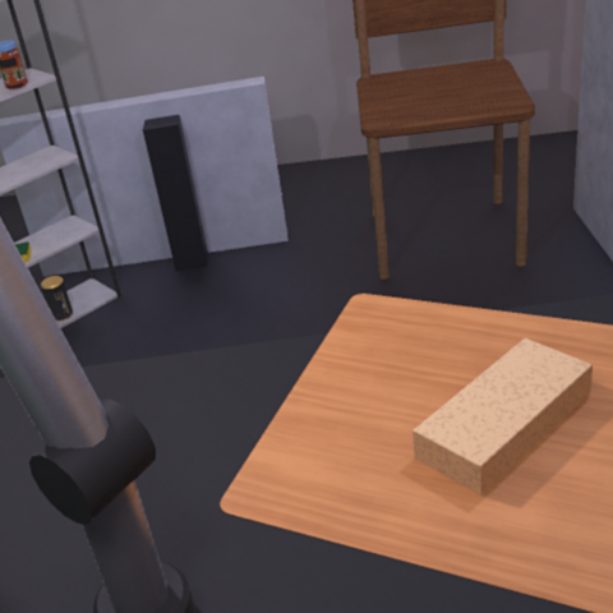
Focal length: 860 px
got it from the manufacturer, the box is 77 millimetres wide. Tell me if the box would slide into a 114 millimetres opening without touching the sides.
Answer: Yes
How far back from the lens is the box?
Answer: The camera is separated from the box by 755 millimetres.
